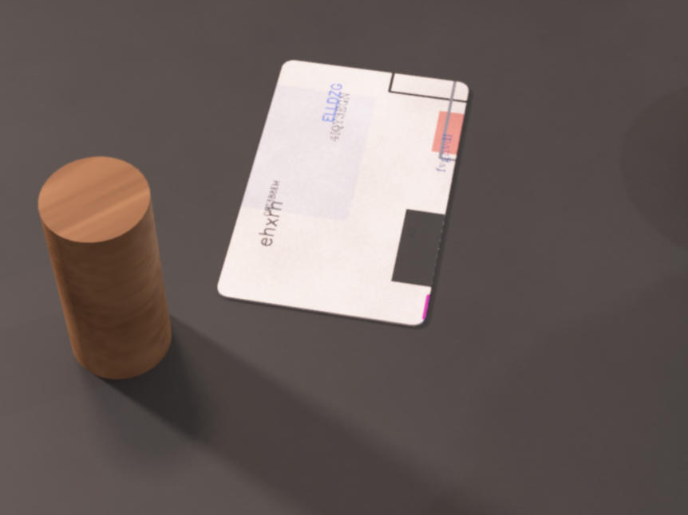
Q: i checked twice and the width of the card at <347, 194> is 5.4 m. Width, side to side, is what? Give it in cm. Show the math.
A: 5.4 m can't be right, so I'll go by the picture.
Distance ≈ 42.4 cm
Edges: (251, 172), (446, 209)
Size in pixels = sqrt((446 - 251)^2 + (209 - 172)^2) = 198 px
Focal length ≈ 1570 px
Real size = distance * size in pixels / focal length = 42.4 * 198 / 1570 = 5.3 cm
